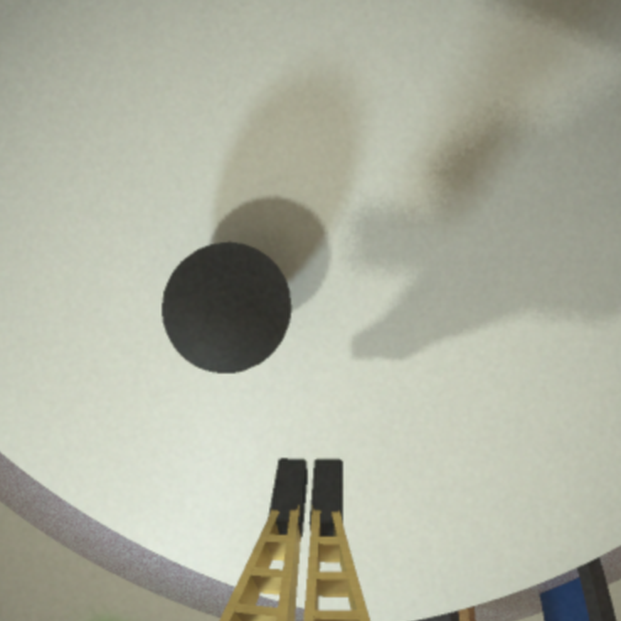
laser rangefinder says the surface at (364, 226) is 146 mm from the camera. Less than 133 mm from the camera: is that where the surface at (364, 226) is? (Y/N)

N

